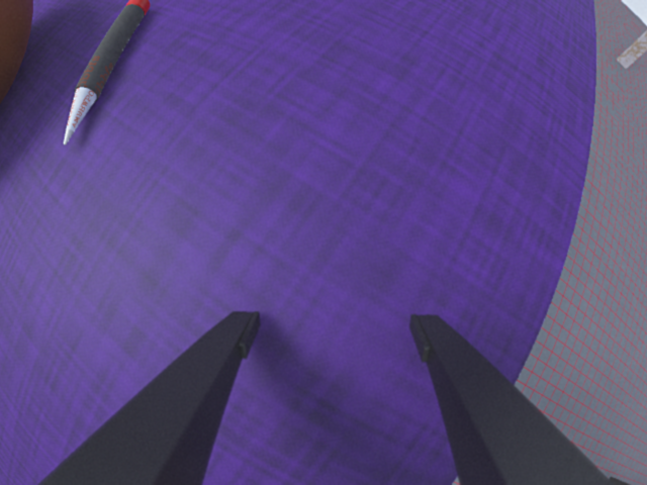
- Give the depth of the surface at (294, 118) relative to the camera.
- about 4.7 inches
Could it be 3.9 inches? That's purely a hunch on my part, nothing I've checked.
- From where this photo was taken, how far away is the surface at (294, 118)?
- about 4.7 inches
